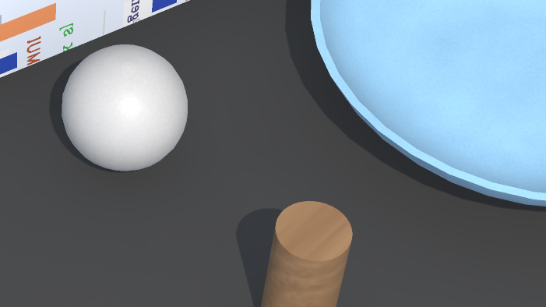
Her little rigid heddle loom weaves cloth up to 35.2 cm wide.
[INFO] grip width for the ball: 3.9 cm
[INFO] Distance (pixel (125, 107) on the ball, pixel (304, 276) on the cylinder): 8.2 cm
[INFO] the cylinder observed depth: 51.2 cm
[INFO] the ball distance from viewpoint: 55.1 cm
